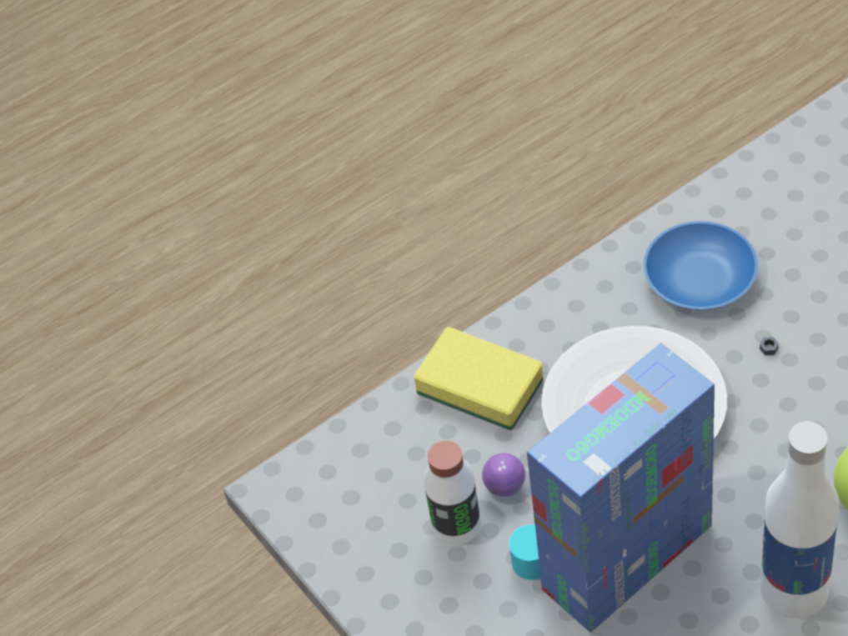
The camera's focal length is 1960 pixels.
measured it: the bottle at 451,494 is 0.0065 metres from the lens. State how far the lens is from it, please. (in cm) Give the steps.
0.0065 metres can't be right, so I'll go by the picture.
Actual size ≈ 4.3 cm
Edges: (426, 496), (475, 488)
Size in the image = √((475 − 426)² + (496 − 488)²) = 50 px
Depth = focal length × actual size / size in the image = 1960 × 4.3 / 50 = 168.6 cm
